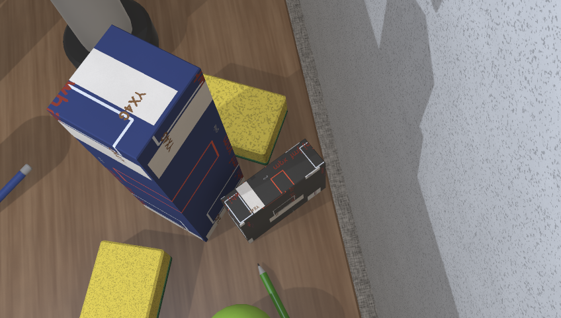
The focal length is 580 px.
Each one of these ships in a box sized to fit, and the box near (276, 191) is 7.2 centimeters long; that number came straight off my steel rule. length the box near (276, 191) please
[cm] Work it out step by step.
Real size = 7.2 cm, as given
So the length is 7.2 cm.
